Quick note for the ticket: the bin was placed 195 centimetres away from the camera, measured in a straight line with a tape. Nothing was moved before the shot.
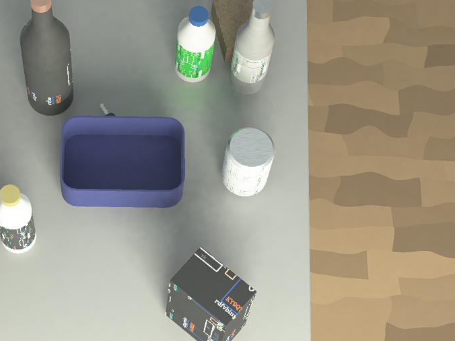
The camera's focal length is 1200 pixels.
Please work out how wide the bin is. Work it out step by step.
Depth = 195.0 cm (from the question)
Endpoints: (60, 160), (184, 162)
Size in pixels = sqrt((184 - 60)**2 + (162 - 160)**2) = 124 px
Real size = depth * size in pixels / focal length = 195.0 * 124 / 1200 = 20.1 cm
